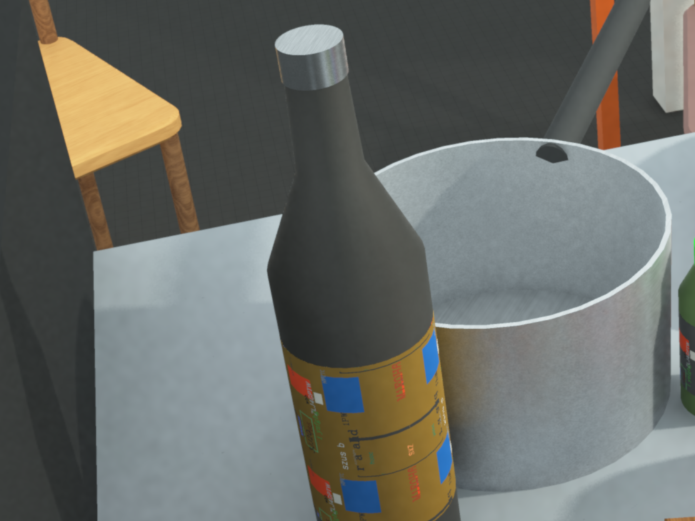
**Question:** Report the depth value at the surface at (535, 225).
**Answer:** Around 96.8 centimeters.

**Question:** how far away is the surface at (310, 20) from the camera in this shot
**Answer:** Roughly 344.3 centimeters.

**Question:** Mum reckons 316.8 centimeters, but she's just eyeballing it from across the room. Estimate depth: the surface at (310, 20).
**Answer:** Roughly 344.3 centimeters.

